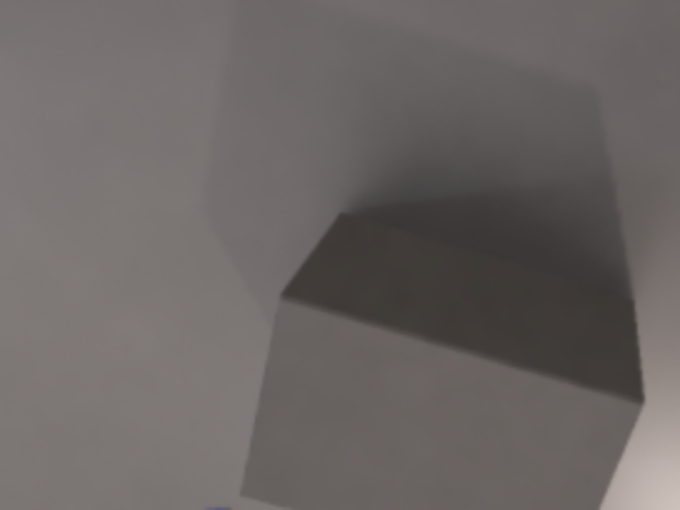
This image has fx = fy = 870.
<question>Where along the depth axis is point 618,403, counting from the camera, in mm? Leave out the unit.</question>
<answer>189</answer>
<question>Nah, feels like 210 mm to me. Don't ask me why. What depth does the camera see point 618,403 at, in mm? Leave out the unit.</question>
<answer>189</answer>
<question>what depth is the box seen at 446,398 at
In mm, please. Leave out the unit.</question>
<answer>200</answer>
